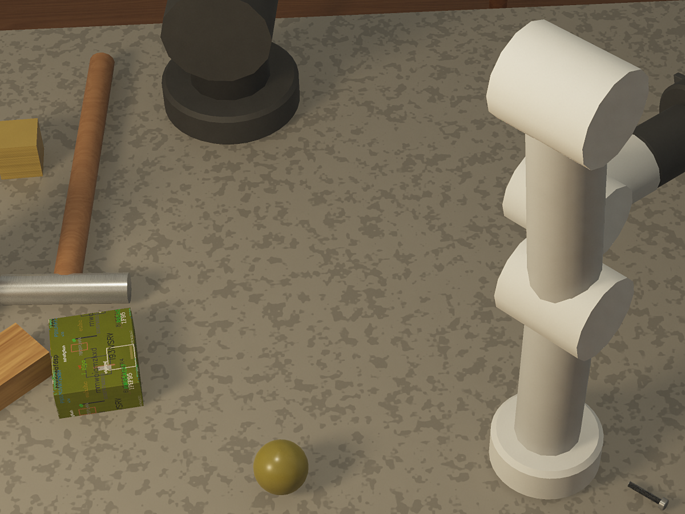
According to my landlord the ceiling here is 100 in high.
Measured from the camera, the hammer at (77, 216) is 55.5 in away.
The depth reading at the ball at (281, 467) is 47.2 in.
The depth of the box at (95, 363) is 50.5 in.
